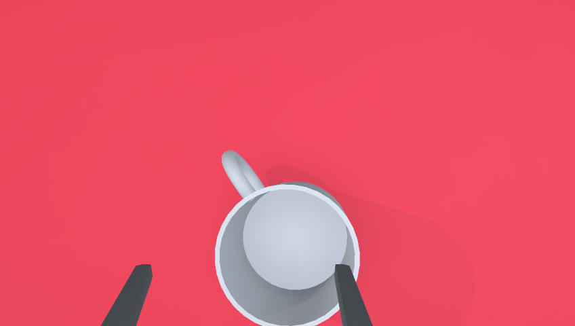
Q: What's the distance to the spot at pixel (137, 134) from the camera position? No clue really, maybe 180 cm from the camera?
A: roughly 38 cm
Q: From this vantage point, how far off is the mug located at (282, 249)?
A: roughly 36 cm
